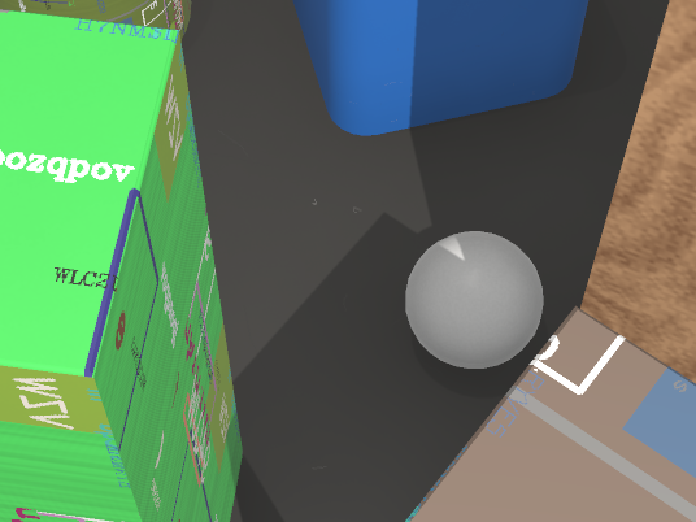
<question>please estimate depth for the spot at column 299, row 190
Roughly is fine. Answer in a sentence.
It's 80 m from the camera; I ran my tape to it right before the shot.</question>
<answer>About 0.49 m, going by the photo. Is 80 m a typo?</answer>
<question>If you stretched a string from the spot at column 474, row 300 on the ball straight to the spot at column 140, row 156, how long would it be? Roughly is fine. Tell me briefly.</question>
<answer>Just about 0.18 m.</answer>
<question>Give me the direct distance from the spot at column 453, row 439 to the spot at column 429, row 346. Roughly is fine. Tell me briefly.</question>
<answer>About 0.03 m.</answer>
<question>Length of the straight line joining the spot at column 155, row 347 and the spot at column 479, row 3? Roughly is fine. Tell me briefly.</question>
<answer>Looks like 0.2 m.</answer>
